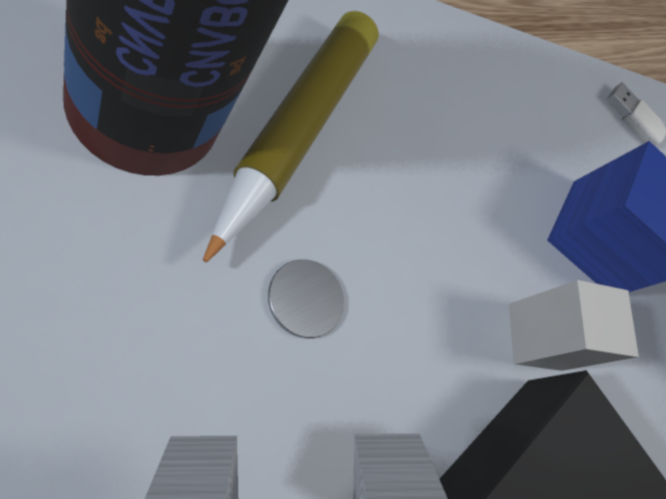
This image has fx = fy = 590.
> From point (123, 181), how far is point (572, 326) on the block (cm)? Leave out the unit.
14.4
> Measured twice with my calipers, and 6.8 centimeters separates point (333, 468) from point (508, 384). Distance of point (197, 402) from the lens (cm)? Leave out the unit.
14.9
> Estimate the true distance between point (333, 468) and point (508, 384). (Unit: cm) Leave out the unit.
6.8
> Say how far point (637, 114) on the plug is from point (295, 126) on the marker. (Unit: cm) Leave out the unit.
17
